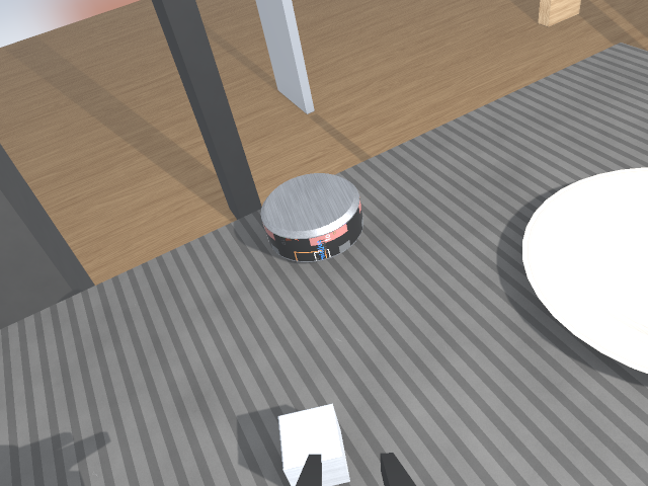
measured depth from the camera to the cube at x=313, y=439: 12 inches.
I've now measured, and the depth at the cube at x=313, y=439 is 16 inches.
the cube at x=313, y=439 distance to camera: 16 inches.
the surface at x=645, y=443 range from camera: 16 inches.
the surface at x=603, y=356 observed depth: 18 inches.
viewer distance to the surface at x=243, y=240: 26 inches.
